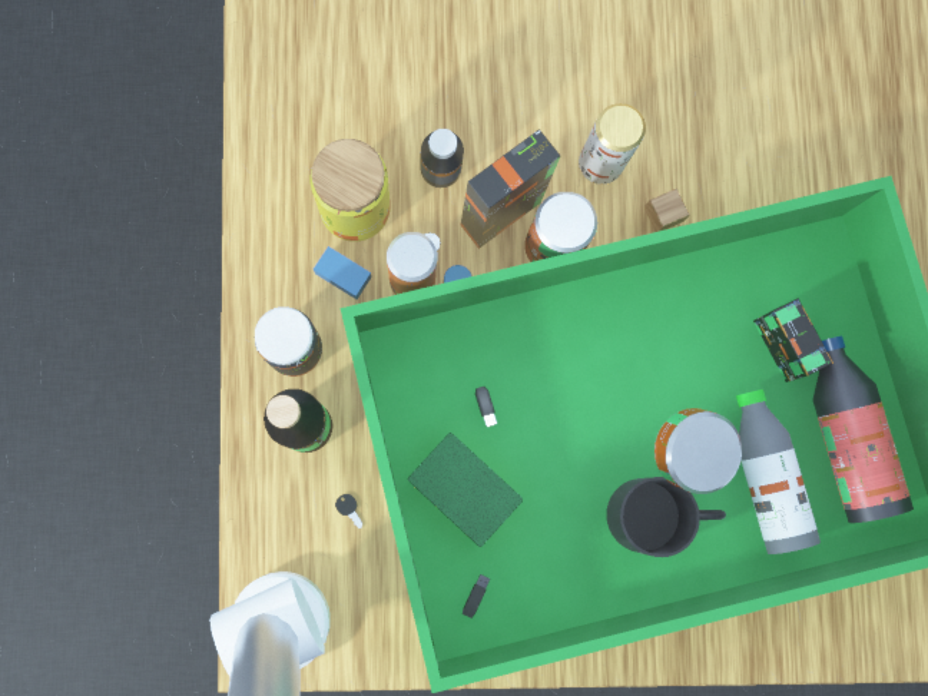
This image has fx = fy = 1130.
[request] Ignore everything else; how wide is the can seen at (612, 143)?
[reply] About 2 inches.
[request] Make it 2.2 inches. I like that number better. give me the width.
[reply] About 2 inches.
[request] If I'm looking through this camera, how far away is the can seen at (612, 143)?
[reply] About 46.7 inches.
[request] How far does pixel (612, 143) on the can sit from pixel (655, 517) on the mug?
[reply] About 16.3 inches.
